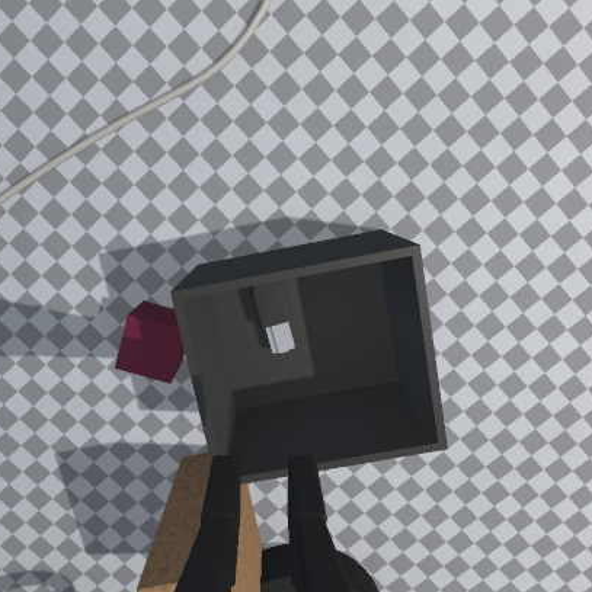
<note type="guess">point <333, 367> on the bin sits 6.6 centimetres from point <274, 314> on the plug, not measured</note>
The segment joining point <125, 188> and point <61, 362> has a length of 10.1 centimetres.
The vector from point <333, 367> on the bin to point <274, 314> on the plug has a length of 4.7 centimetres.
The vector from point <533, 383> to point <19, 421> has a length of 28.3 centimetres.
